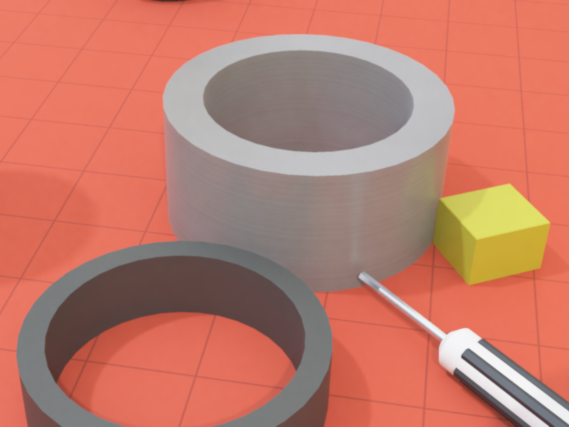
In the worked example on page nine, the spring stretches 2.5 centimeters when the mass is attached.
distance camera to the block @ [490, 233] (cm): 35.2
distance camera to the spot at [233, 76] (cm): 39.4
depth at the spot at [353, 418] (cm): 30.7
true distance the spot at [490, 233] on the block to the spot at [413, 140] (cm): 4.2
